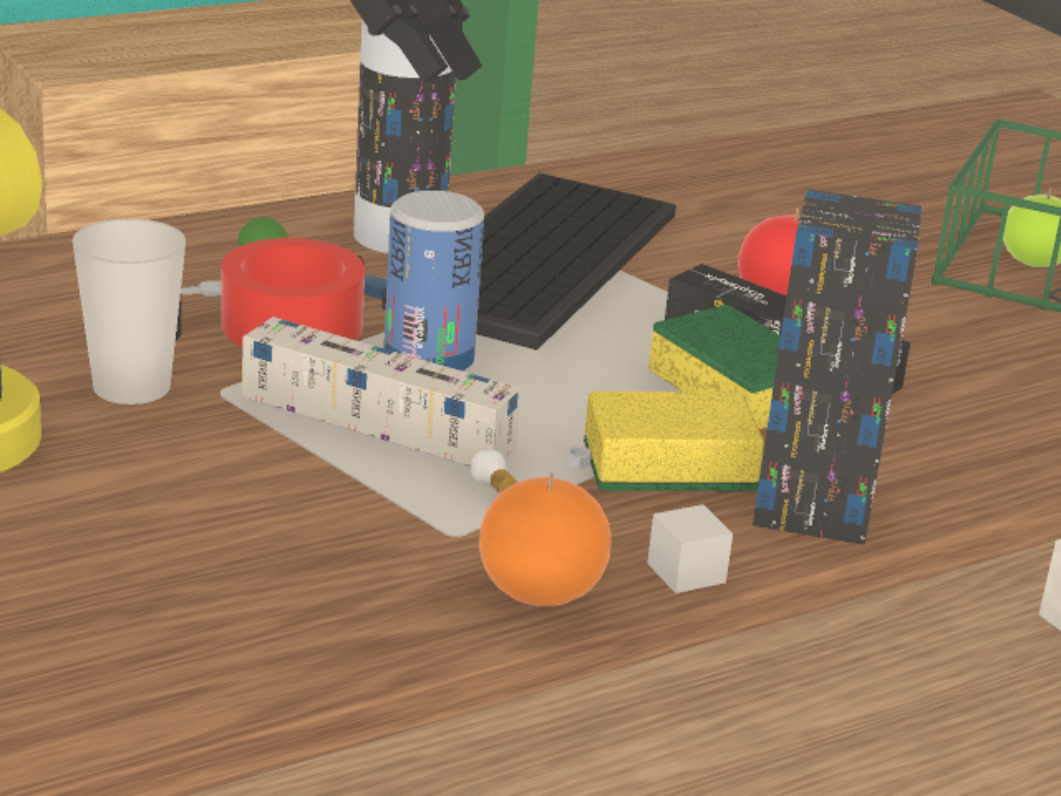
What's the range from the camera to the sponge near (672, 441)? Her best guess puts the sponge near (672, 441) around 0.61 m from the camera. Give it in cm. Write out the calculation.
Physical span ≈ 12.1 cm
Endpoints: (584, 441), (763, 441)
Span in the image = 763 - 584 = 179 px
Focal length ≈ 2030 px
Depth = focal length * physical span / span in the image = 2030 * 12.1 / 179 = 137.2 cm
